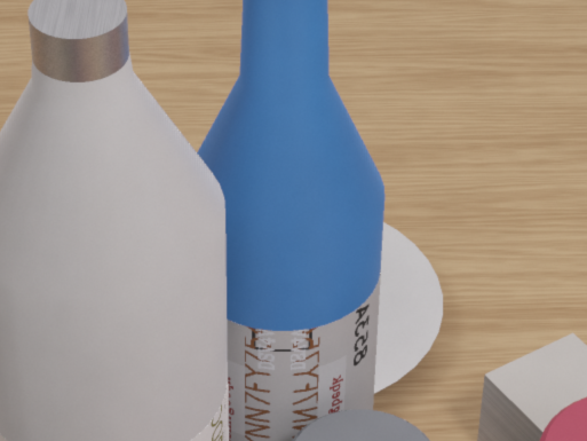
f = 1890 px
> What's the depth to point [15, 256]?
around 58.9 cm
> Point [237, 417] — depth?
around 73.2 cm
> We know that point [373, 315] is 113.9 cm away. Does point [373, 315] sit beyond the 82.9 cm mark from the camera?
yes
